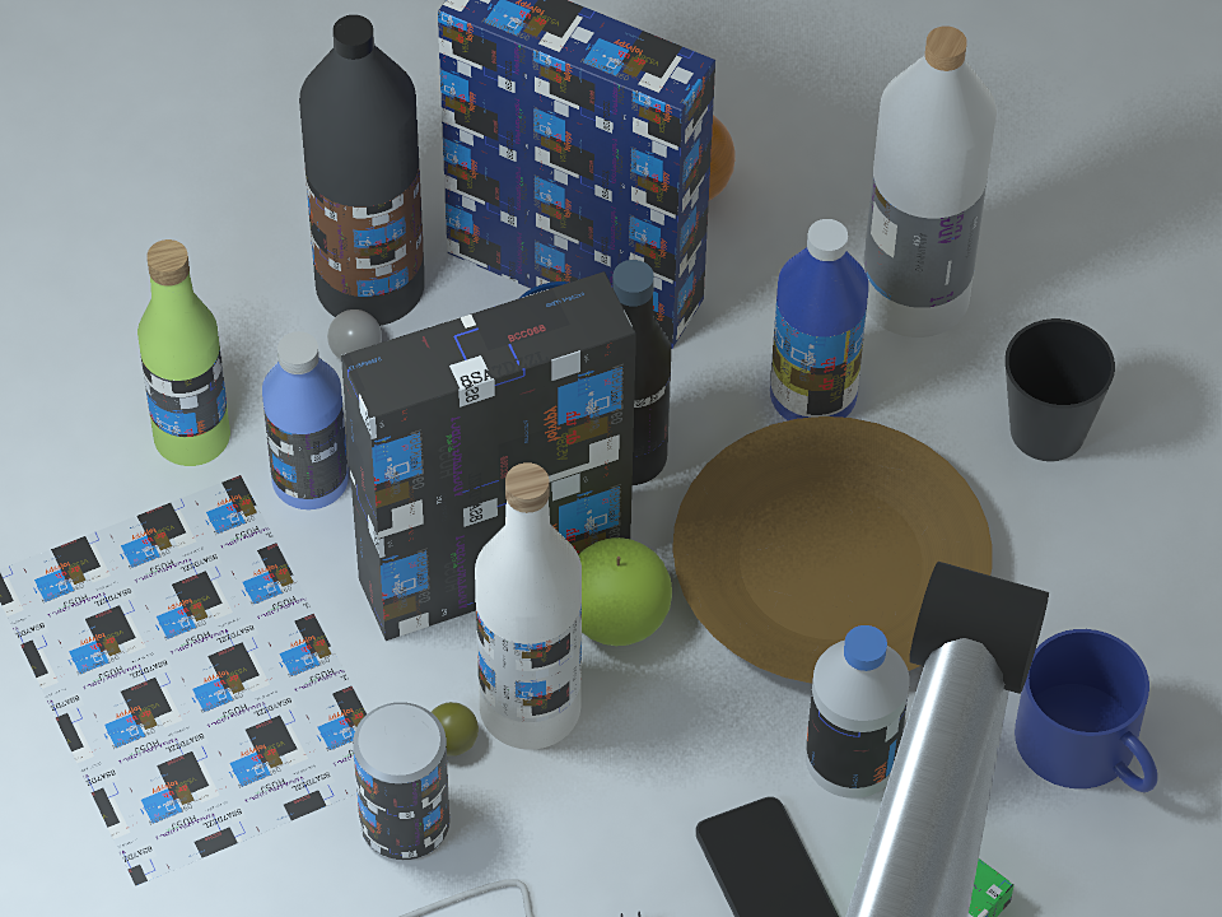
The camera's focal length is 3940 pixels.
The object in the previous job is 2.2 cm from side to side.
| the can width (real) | 6 cm |
